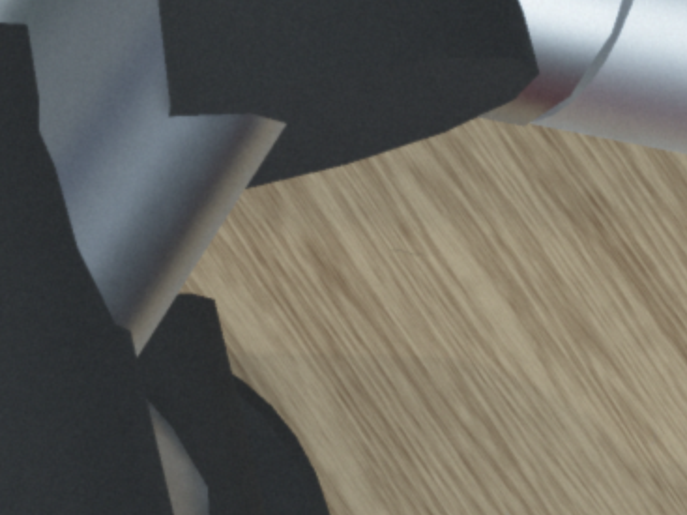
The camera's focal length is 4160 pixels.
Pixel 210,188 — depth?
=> 724 millimeters.
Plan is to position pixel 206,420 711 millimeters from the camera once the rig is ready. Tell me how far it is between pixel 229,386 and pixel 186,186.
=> 351 millimeters.
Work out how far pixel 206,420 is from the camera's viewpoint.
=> 1045 millimeters.
